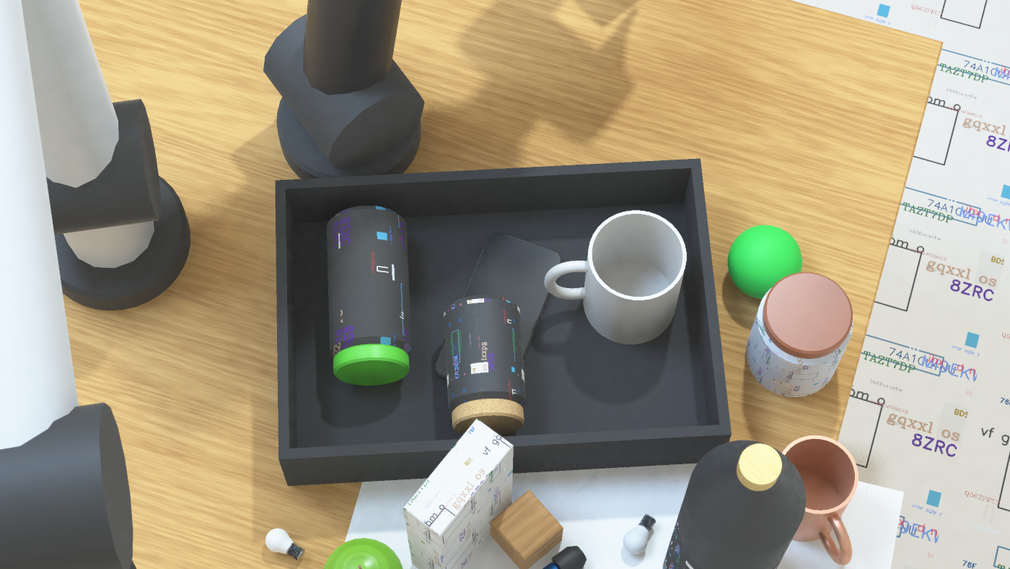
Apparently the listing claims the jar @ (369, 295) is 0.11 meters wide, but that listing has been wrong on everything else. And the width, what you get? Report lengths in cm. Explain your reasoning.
Depth ≈ 164.5 cm
Endpoints: (328, 297), (409, 294)
Size in pixels = √((409 − 328)² + (297 − 294)²) = 81 px
Focal length ≈ 1880 px
Physical size = depth × size in pixels ÷ focal length = 164.5 × 81 ÷ 1880 = 7.1 cm
